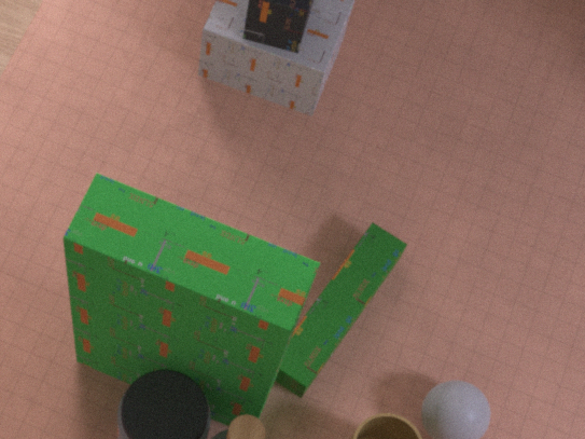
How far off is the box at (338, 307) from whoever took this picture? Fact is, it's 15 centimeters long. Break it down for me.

Real span = 15.0 cm (from the question)
Edge pixels: (282, 385), (390, 233)
Span in pixels = √((390 - 282)² + (385 - 233)²) = 186 px
Focal length ≈ 1180 px
Distance from the camera = focal length × real span / span in pixels = 1180 × 15.0 / 186 = 95.2 cm
